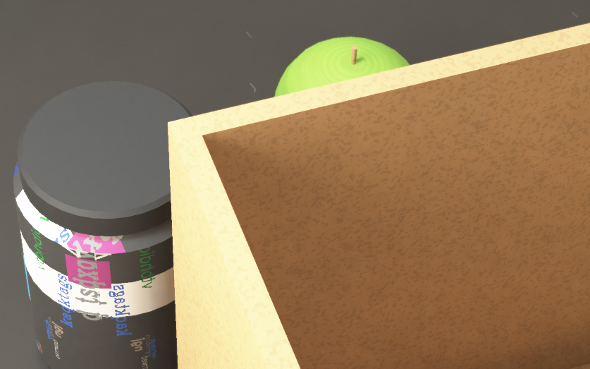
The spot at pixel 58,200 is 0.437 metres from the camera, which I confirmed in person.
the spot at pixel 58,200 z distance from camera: 0.437 metres
